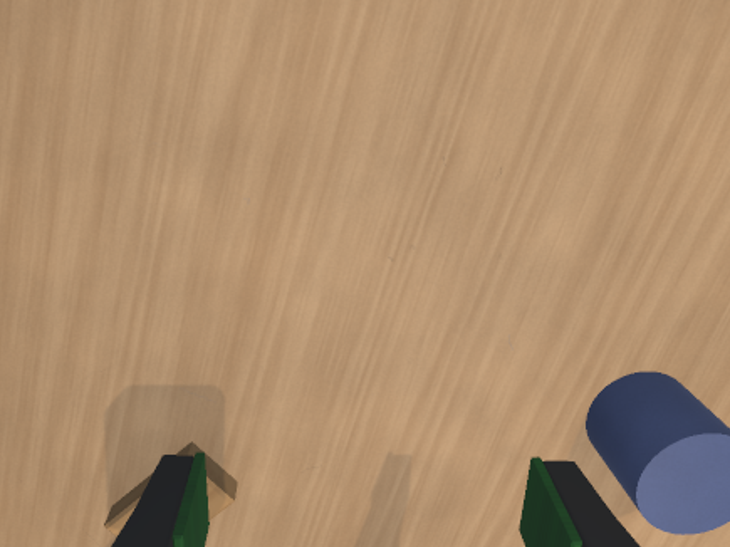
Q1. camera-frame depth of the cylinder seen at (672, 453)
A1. 7.1 inches

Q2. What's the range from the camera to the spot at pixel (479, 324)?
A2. 7.9 inches

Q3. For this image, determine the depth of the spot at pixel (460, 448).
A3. 8.5 inches

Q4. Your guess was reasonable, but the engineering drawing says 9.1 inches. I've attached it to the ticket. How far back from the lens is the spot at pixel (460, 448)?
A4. 9.1 inches

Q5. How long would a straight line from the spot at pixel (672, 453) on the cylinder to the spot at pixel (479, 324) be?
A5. 2.6 inches

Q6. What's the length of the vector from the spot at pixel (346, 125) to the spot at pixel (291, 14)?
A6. 1.3 inches

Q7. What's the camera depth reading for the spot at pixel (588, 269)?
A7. 8.4 inches

